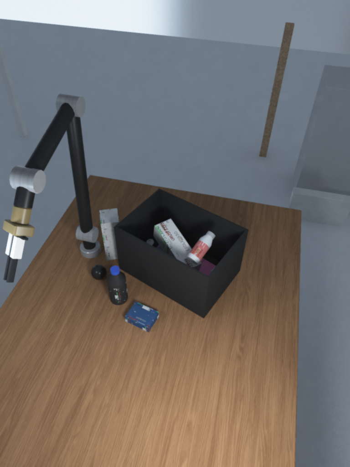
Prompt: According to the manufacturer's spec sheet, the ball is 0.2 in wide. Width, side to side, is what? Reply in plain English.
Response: That 0.2 in doesn't fit this picture. I'd estimate 0.2 feet.

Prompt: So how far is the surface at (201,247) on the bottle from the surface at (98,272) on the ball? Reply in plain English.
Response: 1.3 feet or so.

